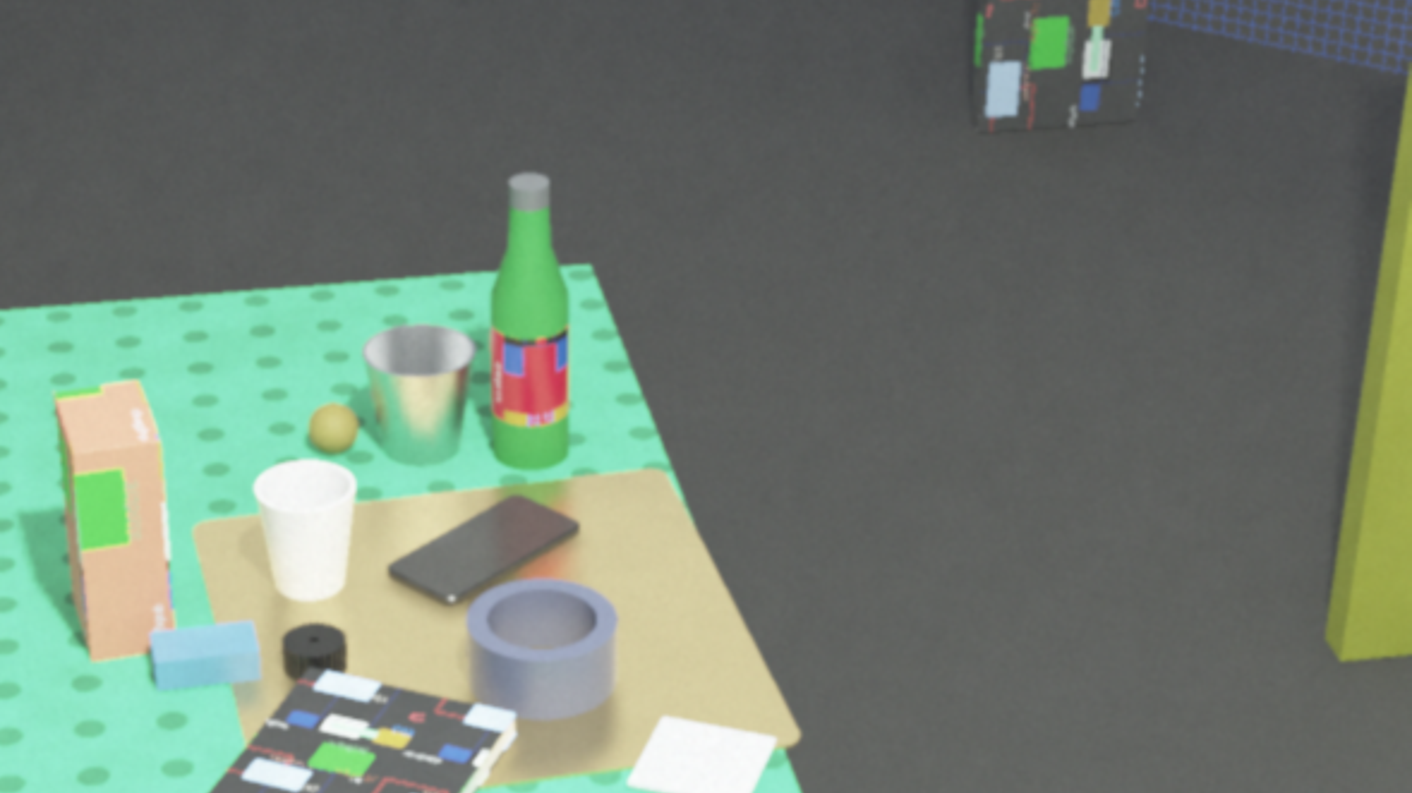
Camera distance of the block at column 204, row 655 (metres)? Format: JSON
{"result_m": 2.19}
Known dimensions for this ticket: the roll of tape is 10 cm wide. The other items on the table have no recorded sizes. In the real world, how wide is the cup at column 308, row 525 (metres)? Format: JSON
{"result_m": 0.06}
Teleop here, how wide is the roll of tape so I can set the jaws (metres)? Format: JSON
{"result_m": 0.1}
